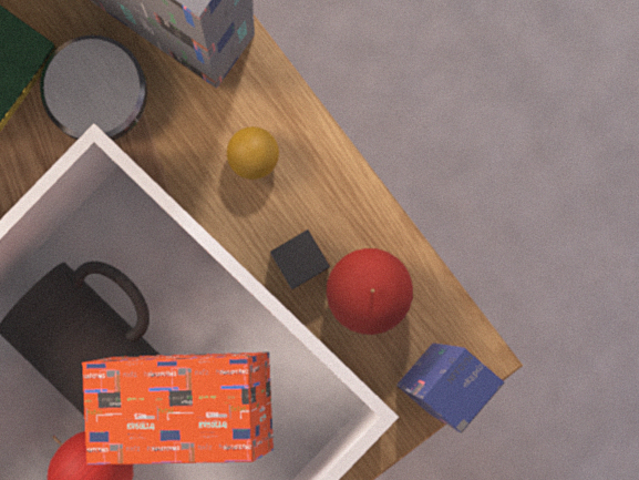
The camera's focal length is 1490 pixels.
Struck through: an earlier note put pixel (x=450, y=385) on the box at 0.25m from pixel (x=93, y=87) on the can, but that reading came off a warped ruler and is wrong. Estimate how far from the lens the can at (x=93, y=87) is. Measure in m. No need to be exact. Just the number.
1.2
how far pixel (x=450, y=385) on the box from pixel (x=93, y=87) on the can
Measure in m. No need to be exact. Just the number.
0.39
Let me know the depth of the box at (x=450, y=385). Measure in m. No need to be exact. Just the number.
1.02
